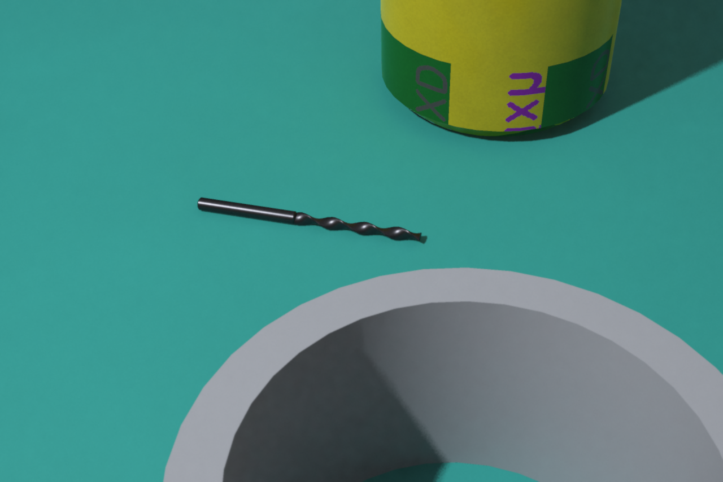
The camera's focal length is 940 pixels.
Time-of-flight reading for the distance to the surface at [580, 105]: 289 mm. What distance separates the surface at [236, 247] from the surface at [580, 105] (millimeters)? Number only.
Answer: 115
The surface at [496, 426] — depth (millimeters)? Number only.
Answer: 192
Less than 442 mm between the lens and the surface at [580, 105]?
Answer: yes
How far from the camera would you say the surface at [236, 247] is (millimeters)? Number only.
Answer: 257
